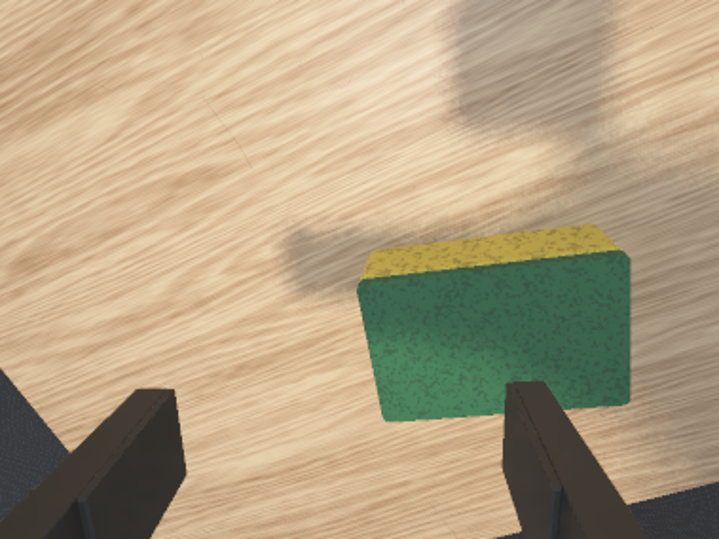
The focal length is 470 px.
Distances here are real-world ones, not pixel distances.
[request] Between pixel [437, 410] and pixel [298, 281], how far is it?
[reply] 80 mm.
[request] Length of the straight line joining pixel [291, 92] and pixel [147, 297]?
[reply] 117 mm.
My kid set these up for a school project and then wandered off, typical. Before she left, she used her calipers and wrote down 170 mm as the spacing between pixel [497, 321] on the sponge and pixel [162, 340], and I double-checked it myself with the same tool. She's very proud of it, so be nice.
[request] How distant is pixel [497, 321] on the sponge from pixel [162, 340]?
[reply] 170 mm.
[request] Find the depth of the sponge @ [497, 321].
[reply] 173 mm.
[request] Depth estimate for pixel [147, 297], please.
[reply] 240 mm.
